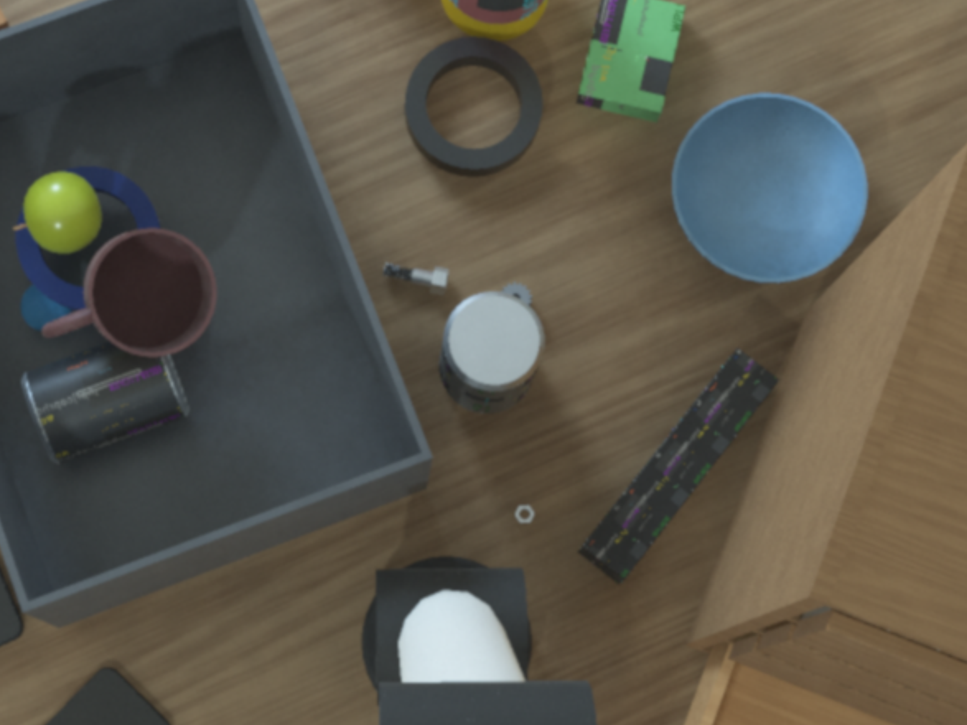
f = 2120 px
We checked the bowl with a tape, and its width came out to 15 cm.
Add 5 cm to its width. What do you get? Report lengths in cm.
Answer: That would be 20 cm.
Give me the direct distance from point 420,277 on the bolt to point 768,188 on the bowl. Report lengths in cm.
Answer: 29 cm
